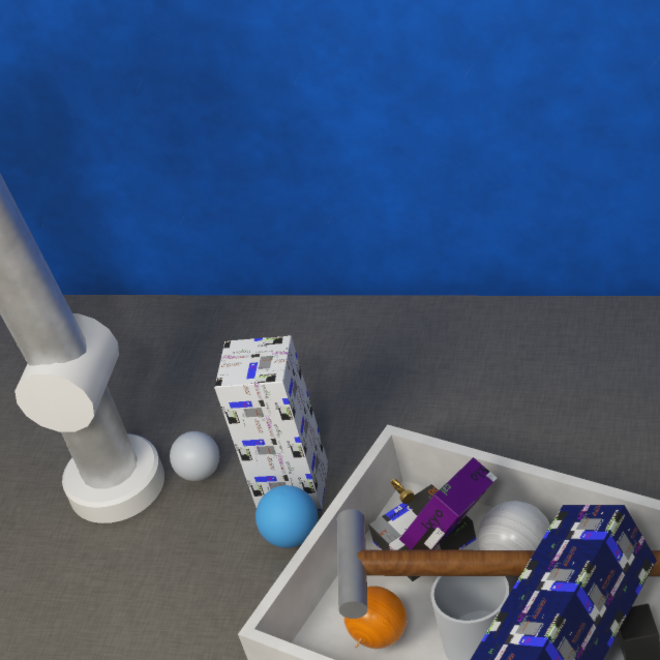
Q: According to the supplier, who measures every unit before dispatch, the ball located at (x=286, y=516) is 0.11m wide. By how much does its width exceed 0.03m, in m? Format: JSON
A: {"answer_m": 0.08}
